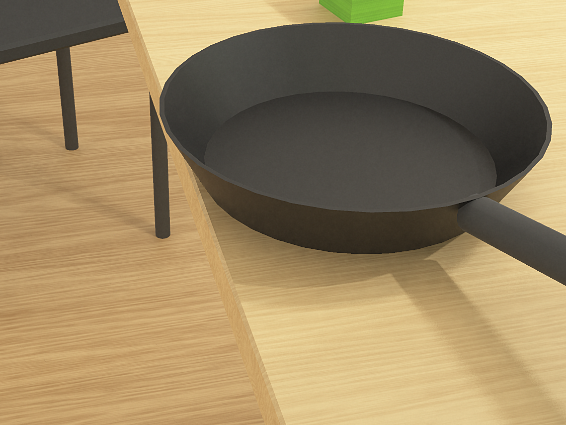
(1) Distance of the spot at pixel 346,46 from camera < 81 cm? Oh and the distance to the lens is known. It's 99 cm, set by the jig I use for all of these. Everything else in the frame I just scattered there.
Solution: nope
